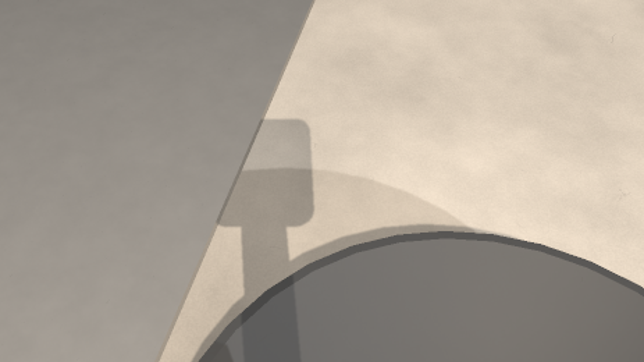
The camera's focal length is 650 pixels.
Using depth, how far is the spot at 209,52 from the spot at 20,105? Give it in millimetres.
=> ~438 millimeters
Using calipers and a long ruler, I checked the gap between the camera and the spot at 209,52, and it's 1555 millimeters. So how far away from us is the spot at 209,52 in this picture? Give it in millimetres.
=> 1555 millimeters
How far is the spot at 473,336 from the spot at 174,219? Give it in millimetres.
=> ~1083 millimeters
